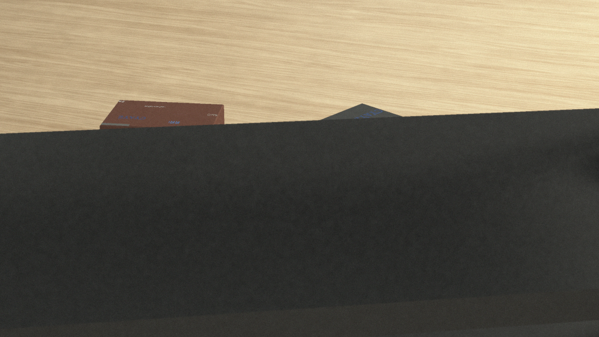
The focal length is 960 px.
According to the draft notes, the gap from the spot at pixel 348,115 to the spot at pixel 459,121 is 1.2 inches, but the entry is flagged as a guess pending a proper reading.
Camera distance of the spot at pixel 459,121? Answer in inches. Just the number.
20.2
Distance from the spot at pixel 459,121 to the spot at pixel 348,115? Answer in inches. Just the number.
13.4
